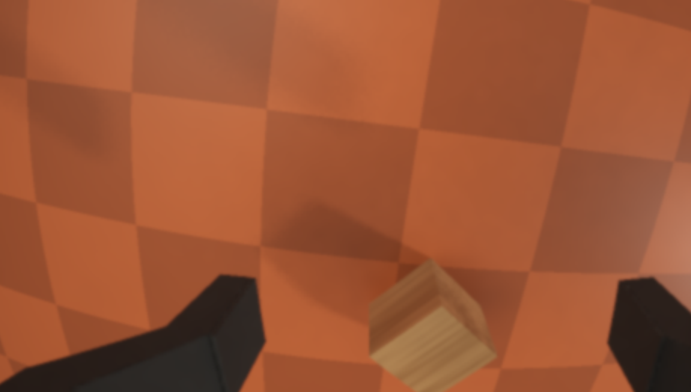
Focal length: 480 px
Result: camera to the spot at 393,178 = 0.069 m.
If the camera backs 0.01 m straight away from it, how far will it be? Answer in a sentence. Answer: That comes to 0.079 m.
